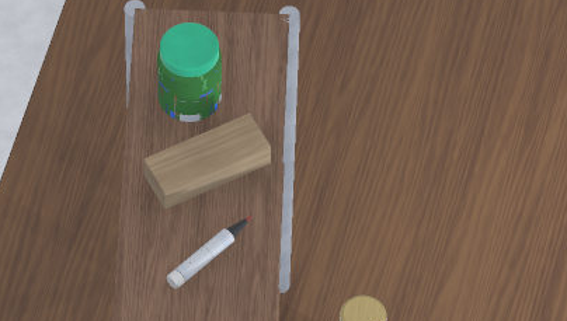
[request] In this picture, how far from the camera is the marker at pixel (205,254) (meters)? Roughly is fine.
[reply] Approximately 3.9 metres
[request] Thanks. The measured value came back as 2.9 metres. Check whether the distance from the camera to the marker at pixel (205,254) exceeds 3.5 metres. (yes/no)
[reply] No
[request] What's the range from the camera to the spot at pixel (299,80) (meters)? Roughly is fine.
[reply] Approximately 3.5 metres
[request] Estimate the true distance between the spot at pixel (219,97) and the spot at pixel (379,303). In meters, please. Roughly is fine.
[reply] Approximately 0.4 metres
